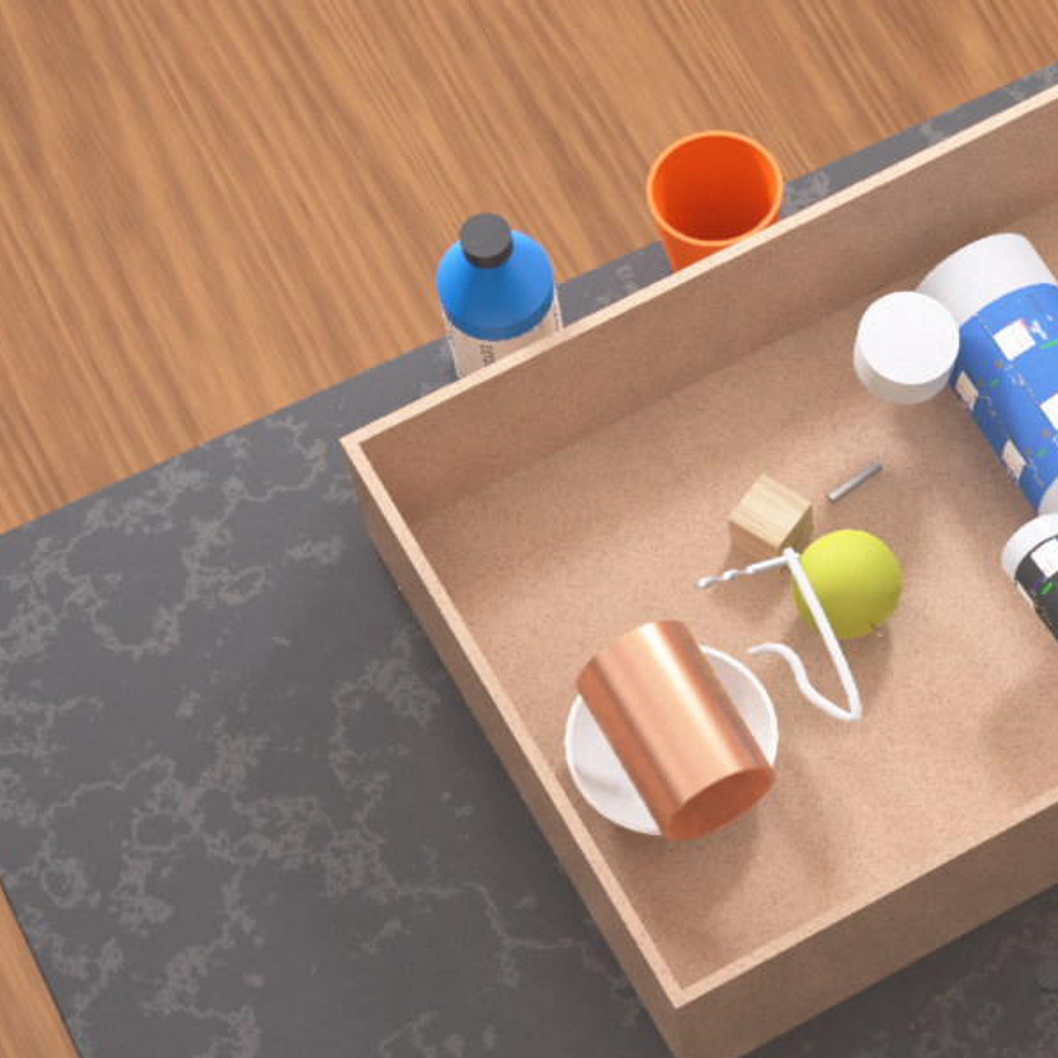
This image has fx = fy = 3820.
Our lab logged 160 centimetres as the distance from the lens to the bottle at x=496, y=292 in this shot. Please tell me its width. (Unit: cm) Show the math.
Distance = 160.0 cm (as stated)
Endpoints: (440, 303), (552, 276)
Apparent size = √((552 - 440)² + (303 - 276)²) = 115 px
True size = distance · apparent size / focal length = 160.0 · 115 / 3820 = 4.8 cm
